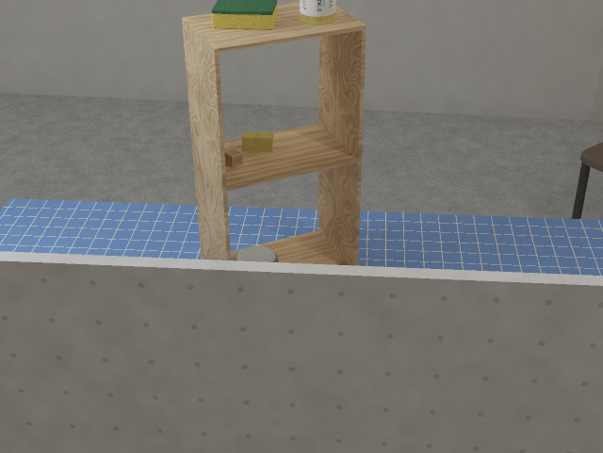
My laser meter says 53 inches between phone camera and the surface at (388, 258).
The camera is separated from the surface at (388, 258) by 53 inches.
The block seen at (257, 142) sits 48 inches from the camera.
